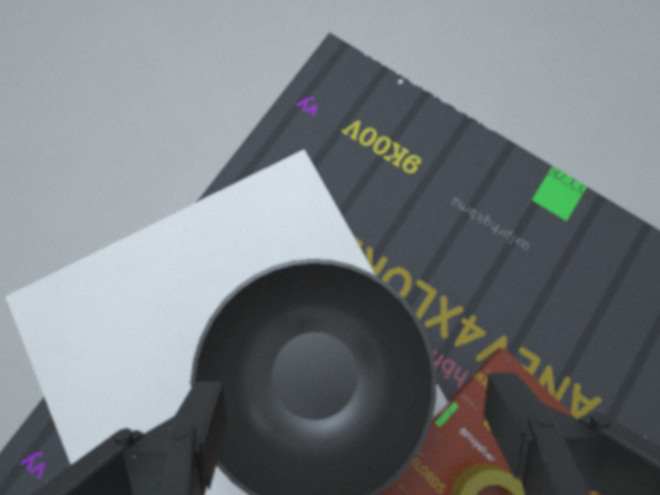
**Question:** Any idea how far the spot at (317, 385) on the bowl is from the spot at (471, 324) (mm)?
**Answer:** around 128 mm

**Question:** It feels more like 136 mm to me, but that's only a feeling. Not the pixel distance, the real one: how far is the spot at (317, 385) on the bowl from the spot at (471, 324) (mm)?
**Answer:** around 128 mm

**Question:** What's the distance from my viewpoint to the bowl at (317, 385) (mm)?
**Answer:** around 342 mm

